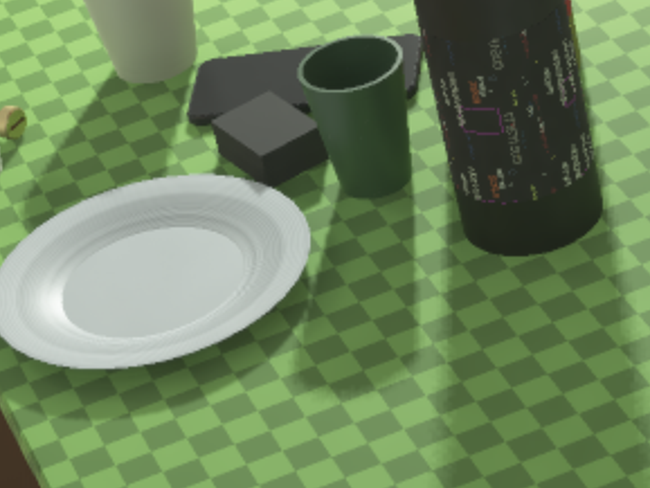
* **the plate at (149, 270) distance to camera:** 215 cm.
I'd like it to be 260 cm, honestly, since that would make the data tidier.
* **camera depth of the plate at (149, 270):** 215 cm.
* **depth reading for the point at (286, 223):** 214 cm.
